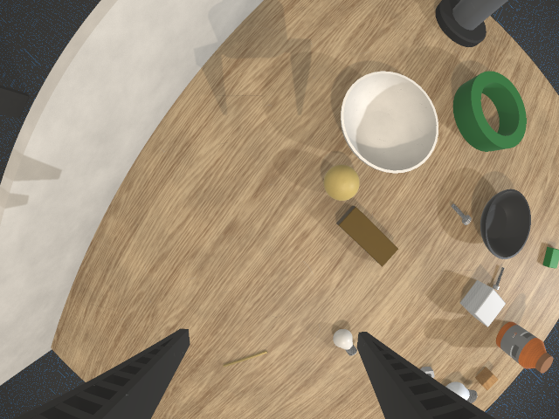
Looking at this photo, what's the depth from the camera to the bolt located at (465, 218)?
around 33 centimetres
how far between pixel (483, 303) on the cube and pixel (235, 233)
around 35.9 centimetres
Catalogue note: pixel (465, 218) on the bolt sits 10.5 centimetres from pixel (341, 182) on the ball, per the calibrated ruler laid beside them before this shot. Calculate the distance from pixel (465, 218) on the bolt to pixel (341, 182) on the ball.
10.5 centimetres
